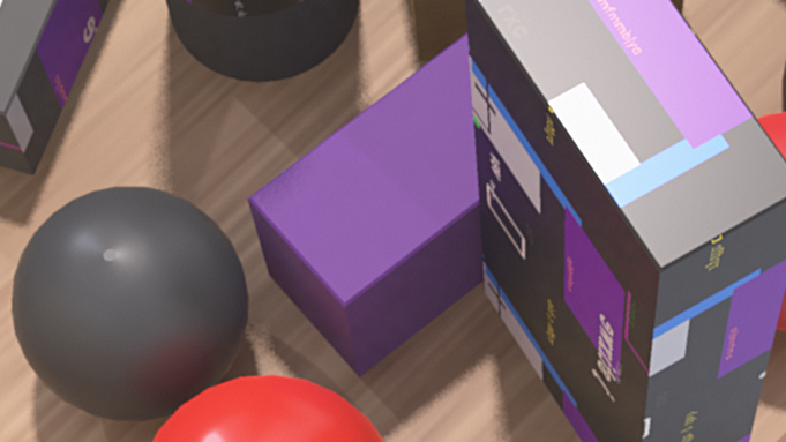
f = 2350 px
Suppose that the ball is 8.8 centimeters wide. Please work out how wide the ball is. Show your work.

True size ~ 8.8 cm (as stated)
No estimate is needed, so the answer is 8.8 cm.
